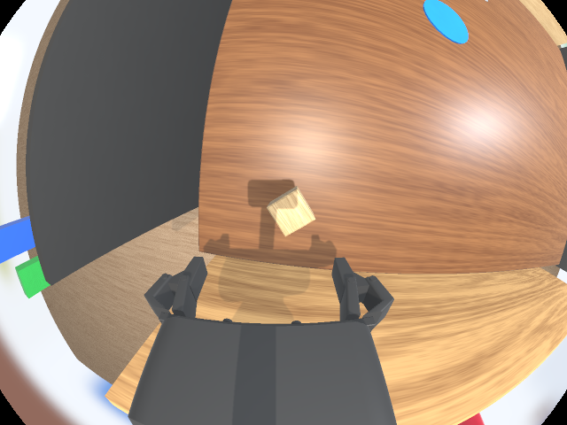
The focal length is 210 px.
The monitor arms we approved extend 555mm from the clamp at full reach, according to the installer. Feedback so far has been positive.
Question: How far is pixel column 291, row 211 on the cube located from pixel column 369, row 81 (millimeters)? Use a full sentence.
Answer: The straight-line distance between pixel column 291, row 211 on the cube and pixel column 369, row 81 is 199mm.

